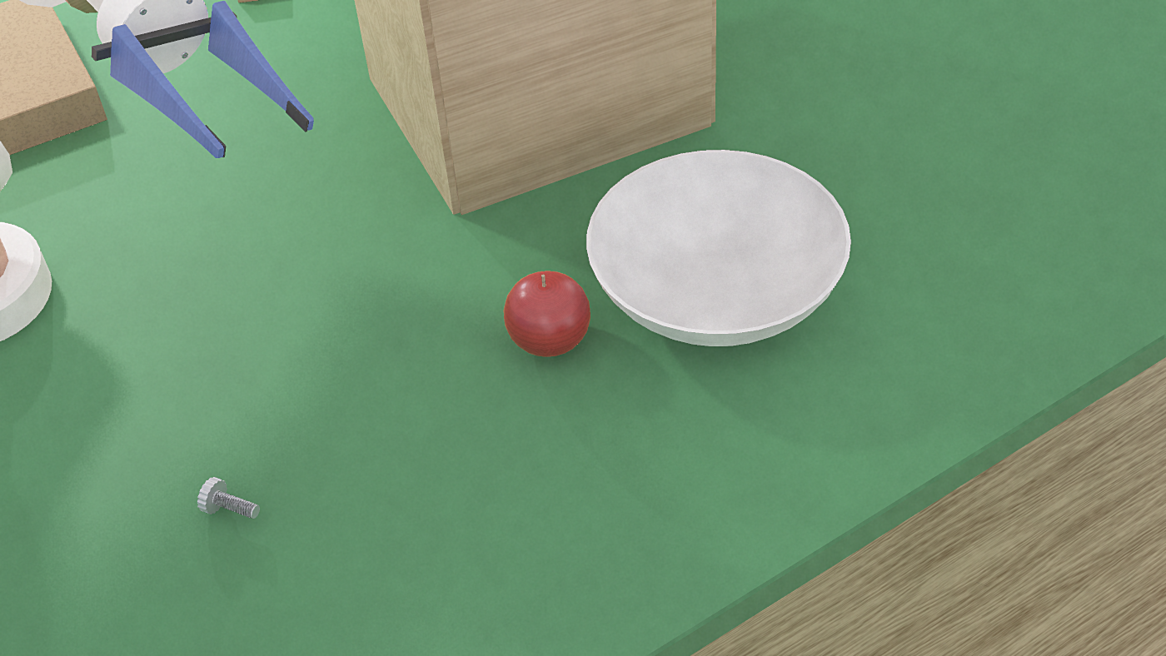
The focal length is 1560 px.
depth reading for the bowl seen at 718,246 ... 1.181 m
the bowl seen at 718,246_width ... 0.188 m
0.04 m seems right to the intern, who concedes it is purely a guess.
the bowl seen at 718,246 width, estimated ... 0.188 m
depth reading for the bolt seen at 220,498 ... 1.032 m
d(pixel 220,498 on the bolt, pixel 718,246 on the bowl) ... 0.411 m
